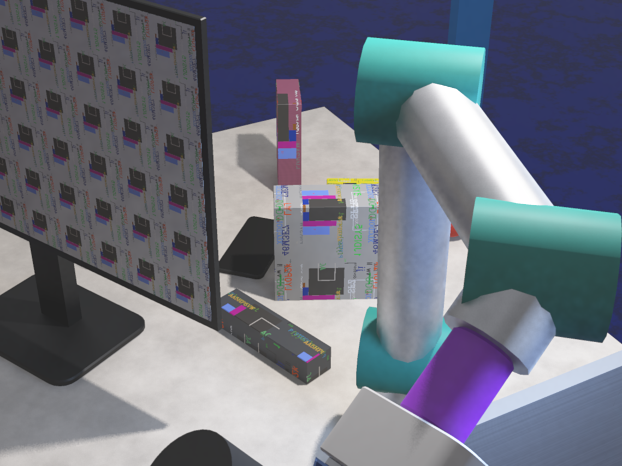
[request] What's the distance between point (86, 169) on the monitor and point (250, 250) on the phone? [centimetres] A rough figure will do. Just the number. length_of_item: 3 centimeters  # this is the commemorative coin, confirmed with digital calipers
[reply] 42
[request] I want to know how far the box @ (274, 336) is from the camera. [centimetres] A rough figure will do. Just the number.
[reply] 133
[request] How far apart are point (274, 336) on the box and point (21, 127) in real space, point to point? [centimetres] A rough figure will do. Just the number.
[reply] 42
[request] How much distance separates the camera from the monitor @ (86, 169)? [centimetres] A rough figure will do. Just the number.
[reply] 118
